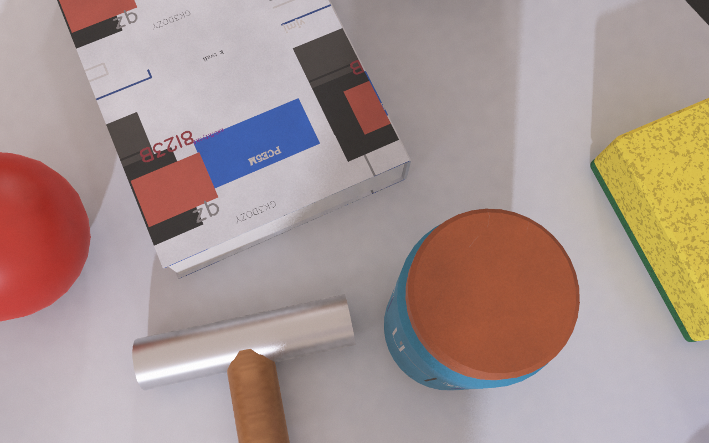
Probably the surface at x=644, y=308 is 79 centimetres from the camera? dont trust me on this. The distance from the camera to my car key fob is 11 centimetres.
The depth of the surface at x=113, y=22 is 37.5 centimetres.
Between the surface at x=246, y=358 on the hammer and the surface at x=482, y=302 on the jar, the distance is 14.5 centimetres.
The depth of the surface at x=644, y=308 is 36.9 centimetres.
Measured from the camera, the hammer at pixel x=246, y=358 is 33.6 centimetres away.
